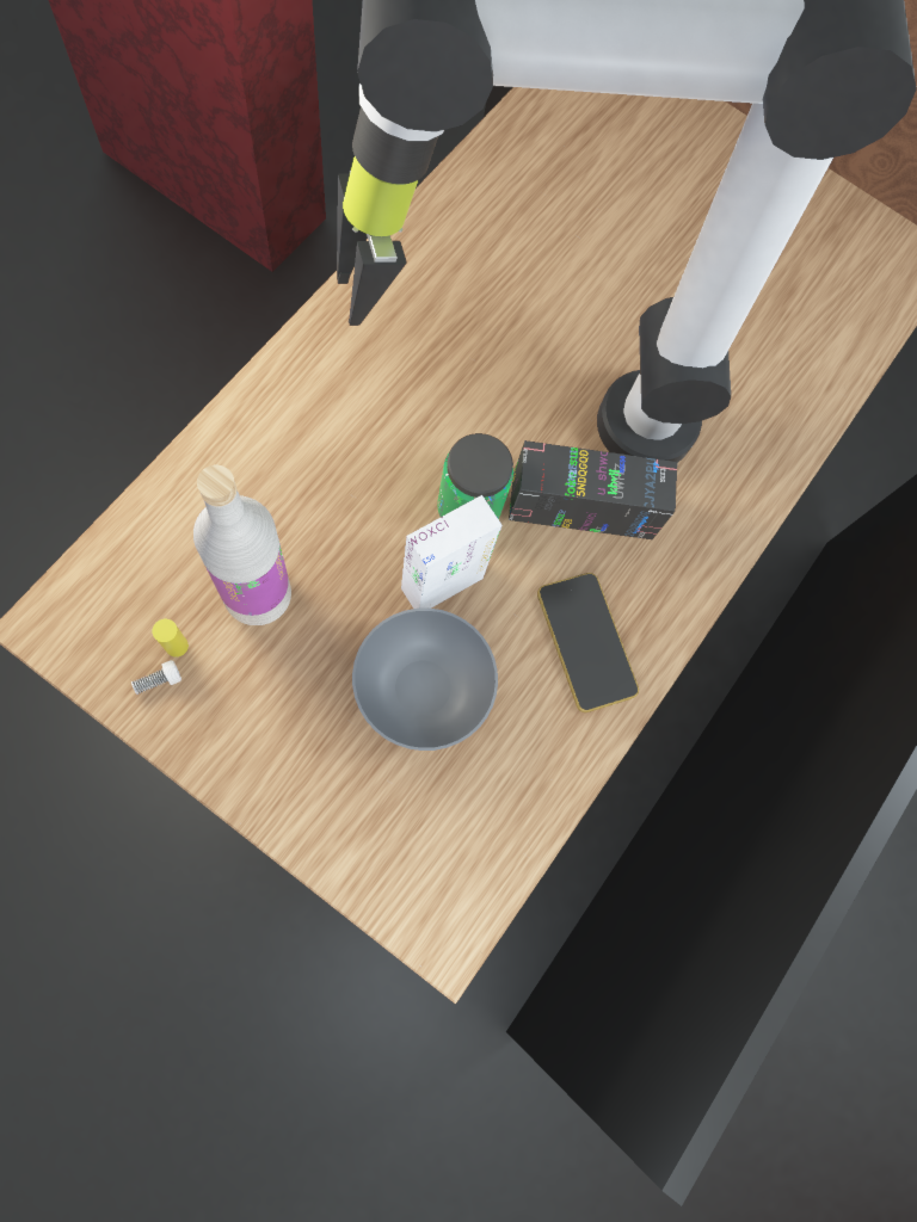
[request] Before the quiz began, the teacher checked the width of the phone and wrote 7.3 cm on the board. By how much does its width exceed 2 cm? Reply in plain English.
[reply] It works out to 5.3 cm.
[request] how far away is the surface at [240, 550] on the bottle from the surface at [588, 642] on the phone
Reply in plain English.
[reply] Straight line: 41 cm.
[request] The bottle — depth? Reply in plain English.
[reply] That's 84 cm.
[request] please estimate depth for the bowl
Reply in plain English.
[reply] The depth is 102.8 cm.
